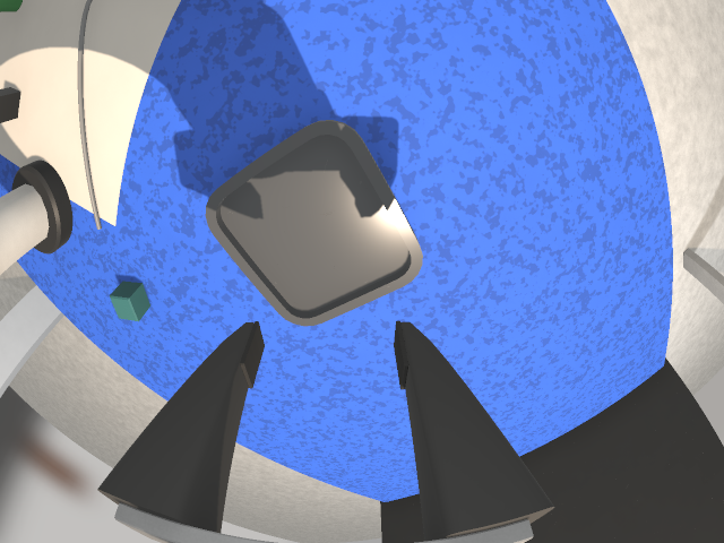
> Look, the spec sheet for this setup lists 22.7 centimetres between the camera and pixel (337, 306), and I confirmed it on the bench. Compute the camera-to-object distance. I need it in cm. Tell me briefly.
The camera is 22.7 centimetres from pixel (337, 306).
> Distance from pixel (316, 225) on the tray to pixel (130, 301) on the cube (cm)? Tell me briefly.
17.3 centimetres
